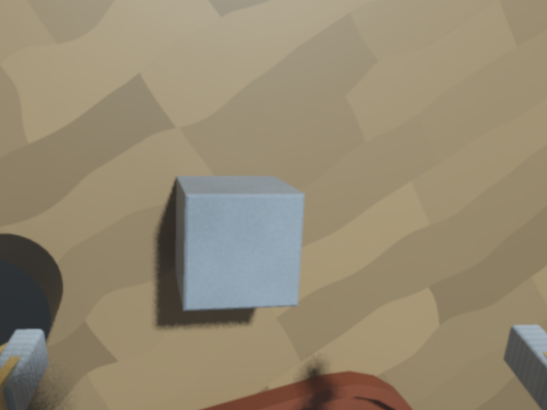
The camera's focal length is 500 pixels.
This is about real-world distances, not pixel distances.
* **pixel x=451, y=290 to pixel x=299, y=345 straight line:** 69 millimeters.
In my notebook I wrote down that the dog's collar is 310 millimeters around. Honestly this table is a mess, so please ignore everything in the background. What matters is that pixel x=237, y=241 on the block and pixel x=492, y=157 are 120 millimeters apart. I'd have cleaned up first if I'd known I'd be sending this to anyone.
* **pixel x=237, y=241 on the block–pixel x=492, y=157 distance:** 120 millimeters.
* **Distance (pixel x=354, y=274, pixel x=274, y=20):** 104 millimeters.
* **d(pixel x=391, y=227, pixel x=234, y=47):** 94 millimeters.
